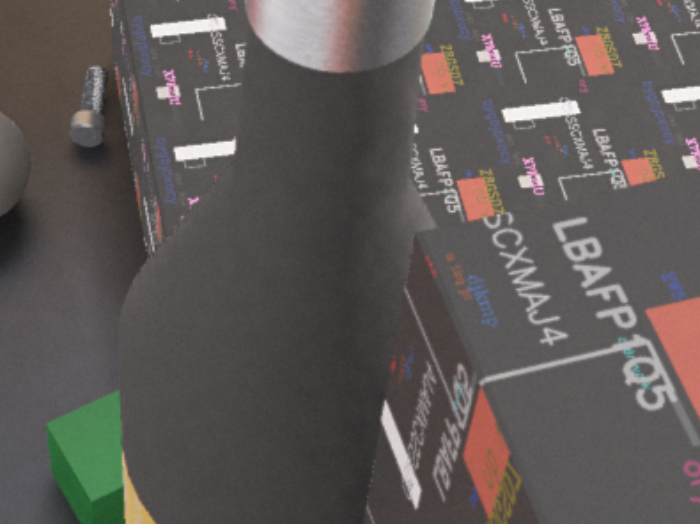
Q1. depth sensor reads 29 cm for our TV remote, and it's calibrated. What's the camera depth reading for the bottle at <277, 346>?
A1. 33.1 cm.

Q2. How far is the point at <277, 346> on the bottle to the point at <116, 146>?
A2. I'd say 31.8 cm.

